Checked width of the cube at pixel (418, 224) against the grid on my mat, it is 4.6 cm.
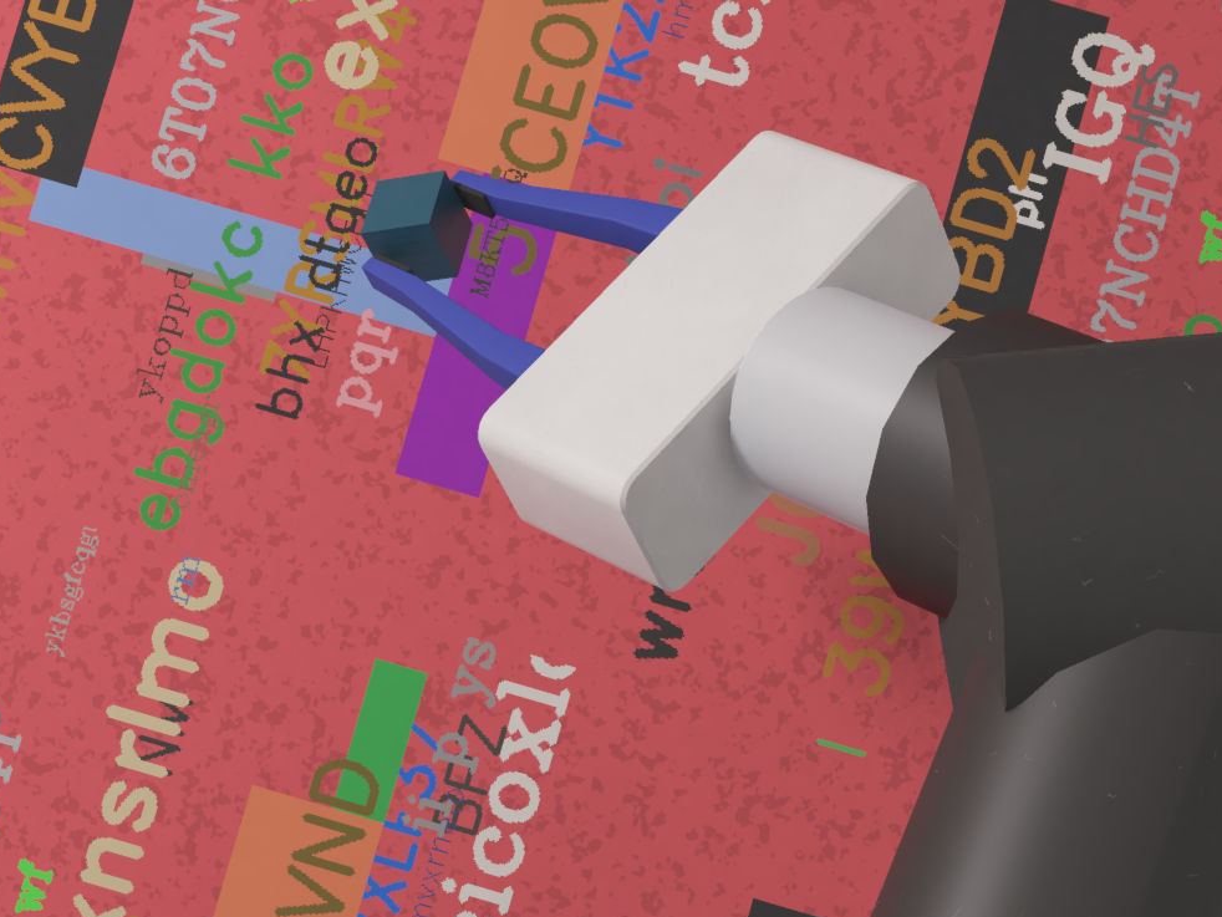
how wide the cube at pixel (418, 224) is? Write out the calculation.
True size ~ 4.6 cm (from the question)
No estimate is needed, so the answer is 4.6 cm.
